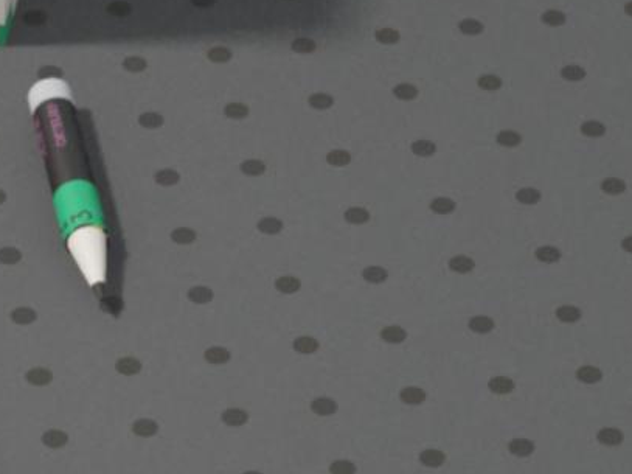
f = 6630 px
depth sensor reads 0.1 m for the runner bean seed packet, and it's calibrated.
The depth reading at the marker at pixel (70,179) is 2.8 m.
